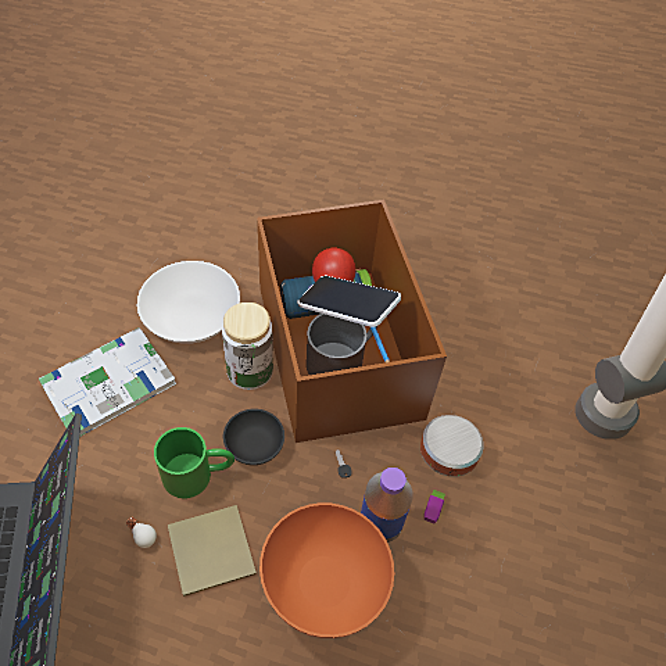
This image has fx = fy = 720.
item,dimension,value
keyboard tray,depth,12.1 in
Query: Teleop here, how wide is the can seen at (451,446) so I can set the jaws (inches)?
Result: 3.2
